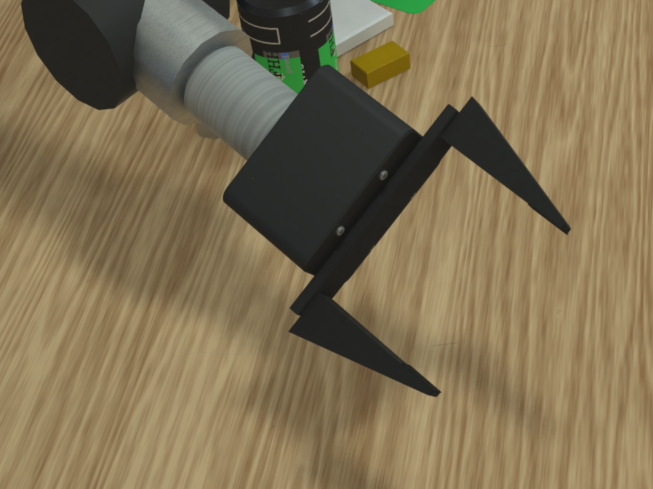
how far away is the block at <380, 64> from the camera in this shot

Seen from the camera, the block at <380, 64> lies at a depth of 1035mm.

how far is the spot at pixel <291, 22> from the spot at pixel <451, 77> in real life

The 3D distance between the spot at pixel <451, 77> and the spot at pixel <291, 22> comes to 173mm.

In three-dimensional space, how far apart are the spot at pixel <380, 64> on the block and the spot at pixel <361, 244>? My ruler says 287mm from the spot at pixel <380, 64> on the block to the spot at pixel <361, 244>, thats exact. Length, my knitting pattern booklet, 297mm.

Measured in 3D, the distance from the spot at pixel <380, 64> on the block to the spot at pixel <361, 244> is 287mm.

